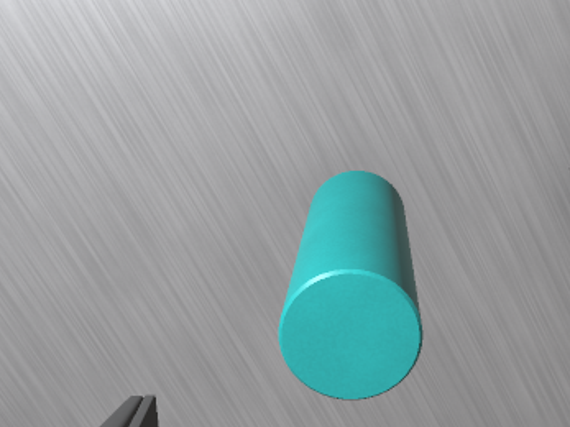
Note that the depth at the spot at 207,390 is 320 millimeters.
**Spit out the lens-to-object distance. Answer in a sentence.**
It's 320 millimeters, as stated.

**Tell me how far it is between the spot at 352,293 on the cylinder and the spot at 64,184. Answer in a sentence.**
I get 155 millimeters.

